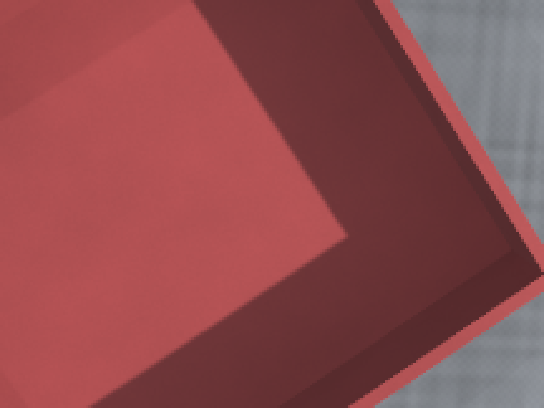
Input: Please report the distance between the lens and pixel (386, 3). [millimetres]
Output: 188 mm
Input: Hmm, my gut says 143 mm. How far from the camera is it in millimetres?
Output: 188 mm
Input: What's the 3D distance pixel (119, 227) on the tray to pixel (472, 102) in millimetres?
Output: 100 mm
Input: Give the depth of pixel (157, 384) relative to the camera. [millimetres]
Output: 230 mm
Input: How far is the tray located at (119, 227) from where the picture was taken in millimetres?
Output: 223 mm
